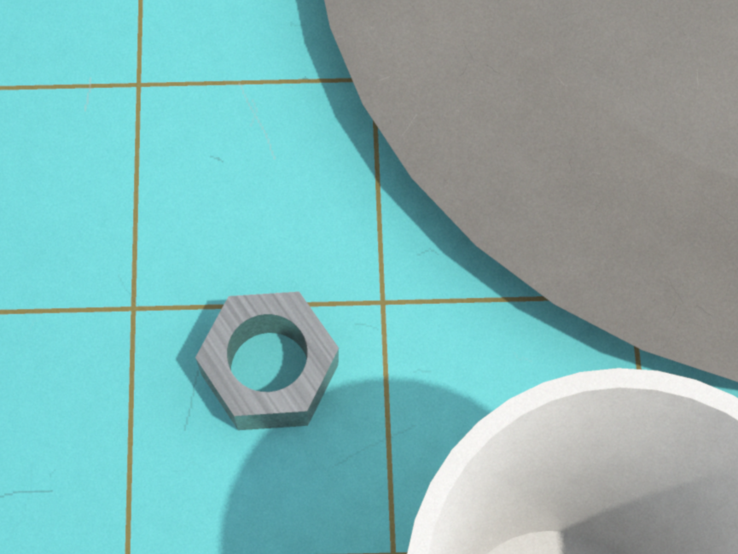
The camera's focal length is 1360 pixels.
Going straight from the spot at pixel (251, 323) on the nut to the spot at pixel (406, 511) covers 2 inches.
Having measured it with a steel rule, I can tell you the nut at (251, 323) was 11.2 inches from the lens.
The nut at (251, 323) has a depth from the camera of 11.2 inches.
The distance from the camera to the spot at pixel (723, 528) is 9.2 inches.
